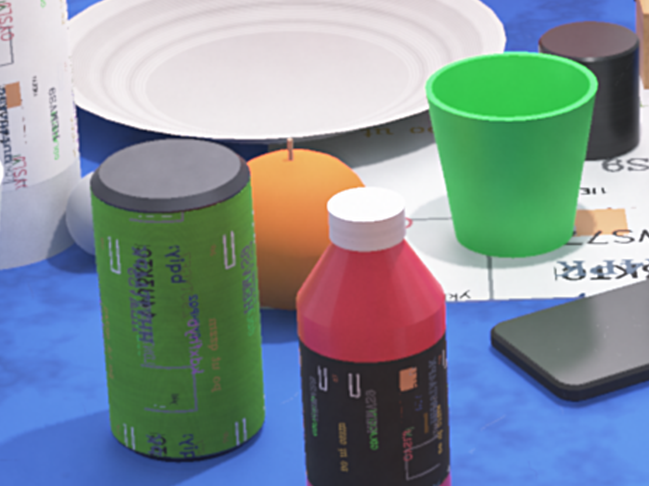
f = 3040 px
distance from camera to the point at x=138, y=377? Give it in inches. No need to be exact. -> 49 in
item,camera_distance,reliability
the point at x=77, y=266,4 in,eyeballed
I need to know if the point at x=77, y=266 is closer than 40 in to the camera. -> No
